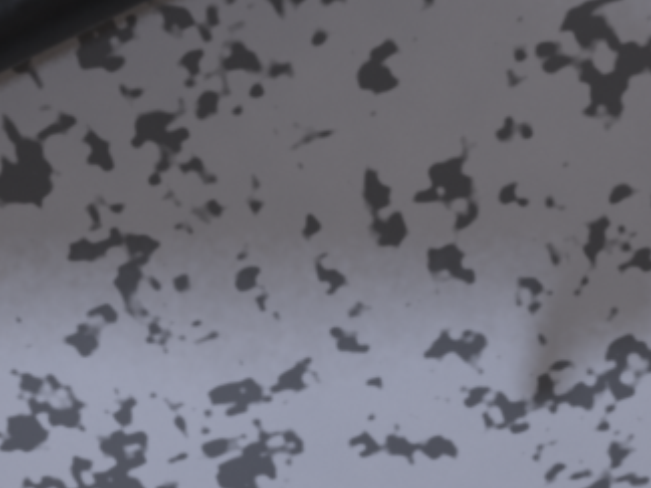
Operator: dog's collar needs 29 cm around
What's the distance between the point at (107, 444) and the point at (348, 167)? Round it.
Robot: 5 cm
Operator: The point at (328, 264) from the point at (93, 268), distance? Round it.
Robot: 3 cm
